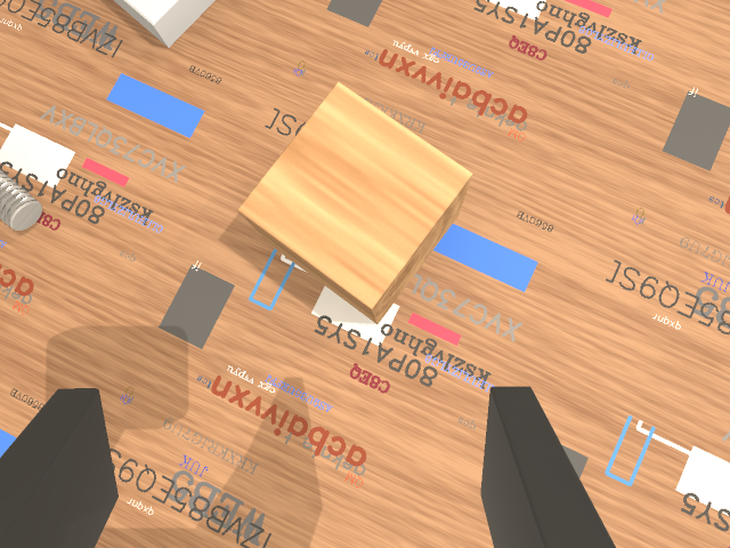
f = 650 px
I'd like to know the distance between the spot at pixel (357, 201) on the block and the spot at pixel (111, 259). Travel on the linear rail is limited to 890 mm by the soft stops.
~126 mm
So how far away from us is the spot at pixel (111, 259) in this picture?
~284 mm
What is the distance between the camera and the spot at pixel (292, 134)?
~289 mm
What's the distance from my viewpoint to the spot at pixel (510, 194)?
~279 mm
